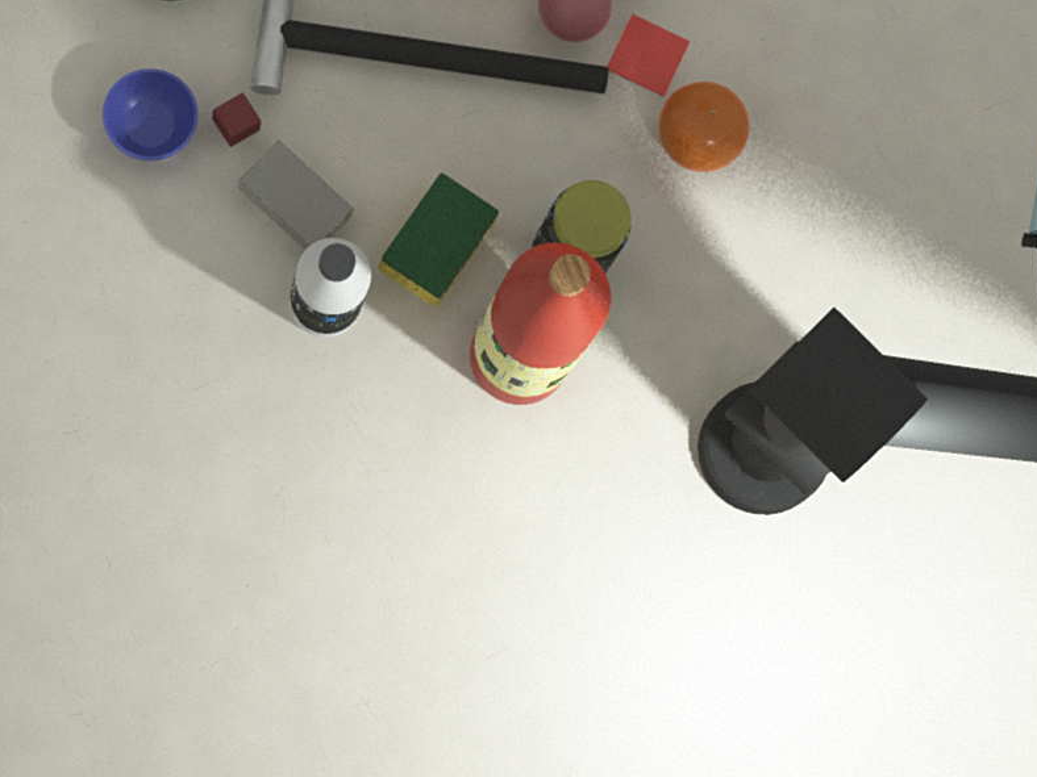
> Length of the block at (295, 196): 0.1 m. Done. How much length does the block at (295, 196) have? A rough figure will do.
0.1 m.
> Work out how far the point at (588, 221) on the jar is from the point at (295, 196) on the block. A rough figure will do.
Approximately 0.3 m.
